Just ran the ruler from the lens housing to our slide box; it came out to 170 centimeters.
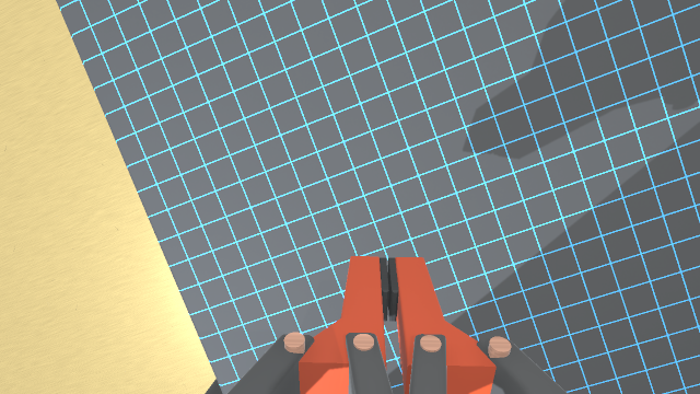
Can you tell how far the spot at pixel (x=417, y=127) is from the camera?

The camera is 16.7 centimeters from the spot at pixel (x=417, y=127).

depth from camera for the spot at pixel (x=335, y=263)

17.8 centimeters, roughly.

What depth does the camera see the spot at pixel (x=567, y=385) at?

Depth: 17.4 centimeters.

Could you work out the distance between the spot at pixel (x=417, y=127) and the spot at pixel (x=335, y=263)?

Roughly 5.9 centimeters in a straight line.

